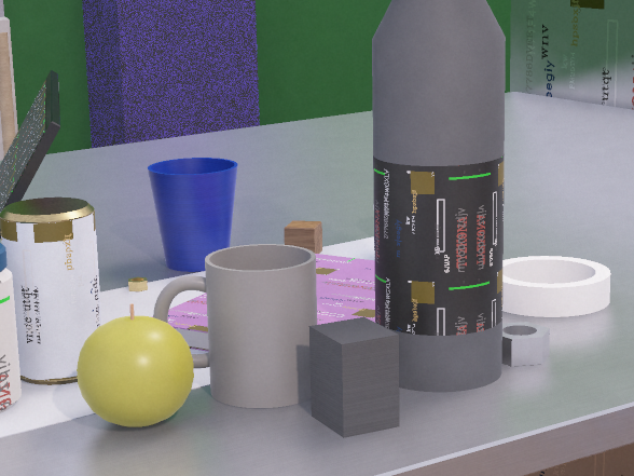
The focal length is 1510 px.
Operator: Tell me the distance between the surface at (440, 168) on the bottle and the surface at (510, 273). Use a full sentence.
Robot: From the surface at (440, 168) on the bottle to the surface at (510, 273) it is 29 cm.
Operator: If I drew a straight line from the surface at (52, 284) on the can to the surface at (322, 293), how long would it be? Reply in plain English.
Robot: Straight-line distance, the surface at (52, 284) on the can to the surface at (322, 293): 25.9 cm.
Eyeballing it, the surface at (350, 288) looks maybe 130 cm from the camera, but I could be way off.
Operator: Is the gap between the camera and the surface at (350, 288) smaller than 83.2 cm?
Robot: no
